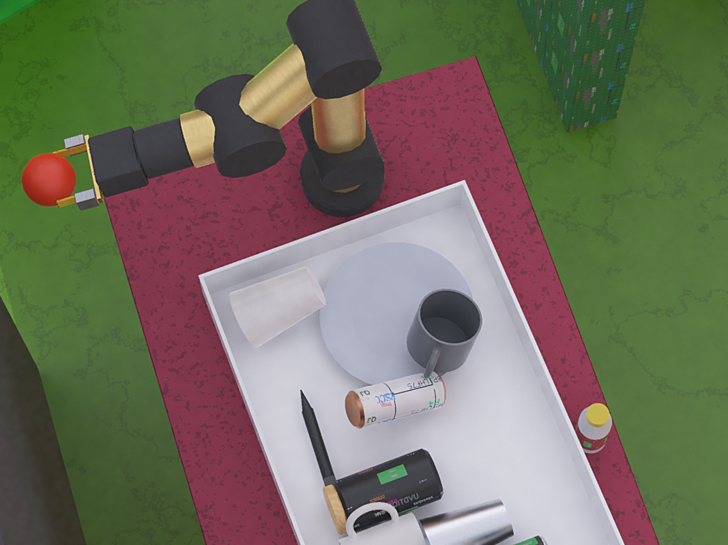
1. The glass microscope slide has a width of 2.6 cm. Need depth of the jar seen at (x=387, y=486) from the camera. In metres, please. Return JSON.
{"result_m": 2.73}
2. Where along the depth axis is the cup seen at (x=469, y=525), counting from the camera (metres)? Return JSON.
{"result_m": 2.71}
